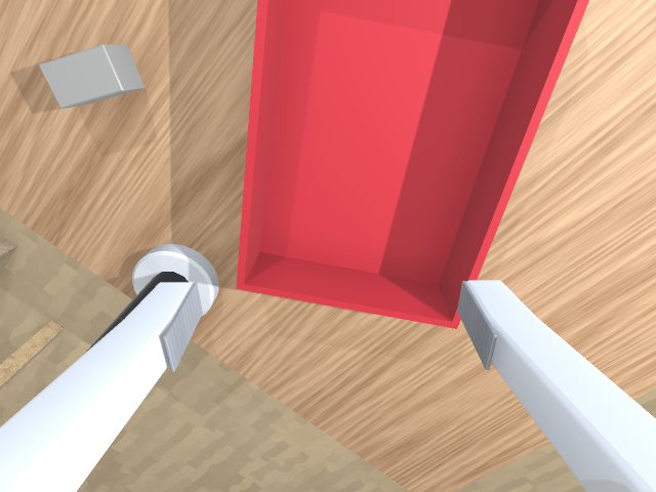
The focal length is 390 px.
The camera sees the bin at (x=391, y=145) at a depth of 35 cm.
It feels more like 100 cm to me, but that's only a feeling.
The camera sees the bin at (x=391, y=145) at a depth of 35 cm.
